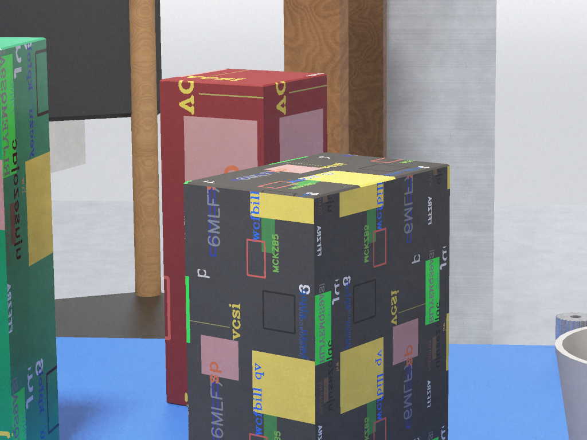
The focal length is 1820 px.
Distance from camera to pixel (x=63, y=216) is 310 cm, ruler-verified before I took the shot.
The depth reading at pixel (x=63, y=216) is 310 cm.
